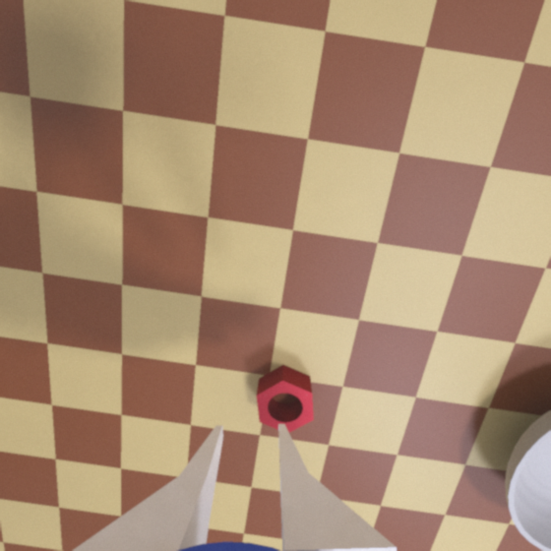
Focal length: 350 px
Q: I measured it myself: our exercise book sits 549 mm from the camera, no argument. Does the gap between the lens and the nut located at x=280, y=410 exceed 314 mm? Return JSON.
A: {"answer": false}
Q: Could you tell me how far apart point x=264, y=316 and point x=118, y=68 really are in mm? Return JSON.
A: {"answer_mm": 145}
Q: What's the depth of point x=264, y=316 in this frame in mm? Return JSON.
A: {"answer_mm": 203}
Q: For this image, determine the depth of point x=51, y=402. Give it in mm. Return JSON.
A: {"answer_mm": 228}
